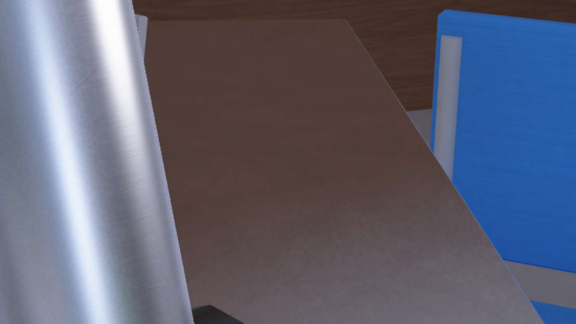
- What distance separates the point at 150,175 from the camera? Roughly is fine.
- The point at 150,175 sits about 45 centimetres away.
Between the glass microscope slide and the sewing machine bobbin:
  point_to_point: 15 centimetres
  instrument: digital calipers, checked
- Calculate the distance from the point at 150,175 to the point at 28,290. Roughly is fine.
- Close to 6 centimetres.
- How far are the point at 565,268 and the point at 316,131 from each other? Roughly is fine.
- Roughly 51 centimetres in a straight line.
